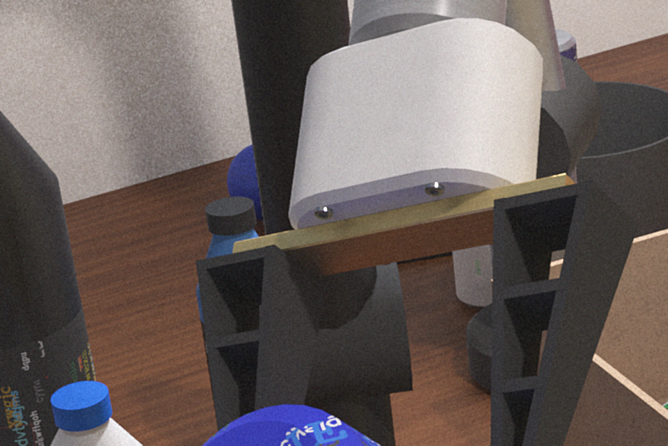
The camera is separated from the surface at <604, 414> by 98.6 centimeters.
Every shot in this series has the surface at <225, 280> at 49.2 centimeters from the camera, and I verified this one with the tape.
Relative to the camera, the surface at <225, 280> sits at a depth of 49.2 centimeters.
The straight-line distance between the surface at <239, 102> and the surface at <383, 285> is 82 centimeters.
